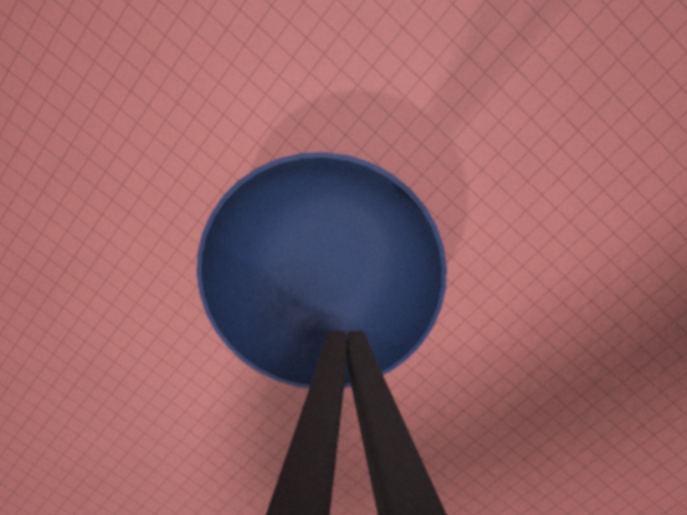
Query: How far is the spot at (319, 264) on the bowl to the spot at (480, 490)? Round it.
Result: I'd say 25 cm.
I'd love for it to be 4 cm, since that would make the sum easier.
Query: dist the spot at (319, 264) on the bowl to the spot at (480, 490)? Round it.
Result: 25 cm or so.
